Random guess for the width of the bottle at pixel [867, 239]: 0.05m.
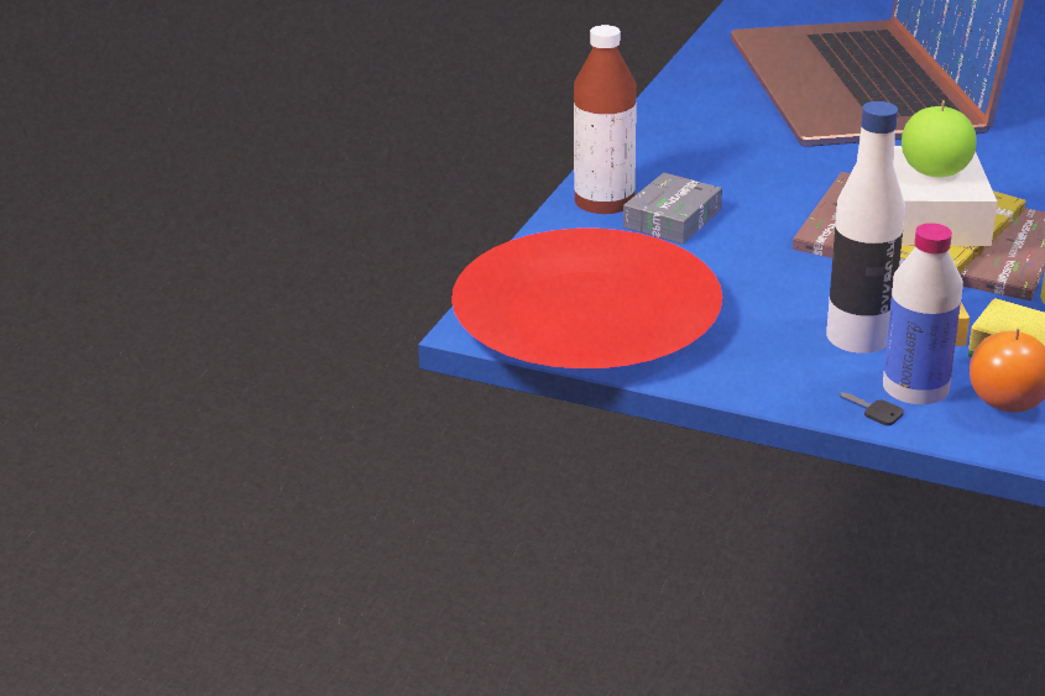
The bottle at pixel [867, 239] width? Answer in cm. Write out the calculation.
Depth ≈ 140.6 cm
Edges: (836, 223), (901, 230)
Apparent size = √((901 - 836)² + (230 - 223)²) = 65 px
Focal length ≈ 1600 px
Actual size = depth × apparent size / focal length = 140.6 × 65 / 1600 = 5.7 cm
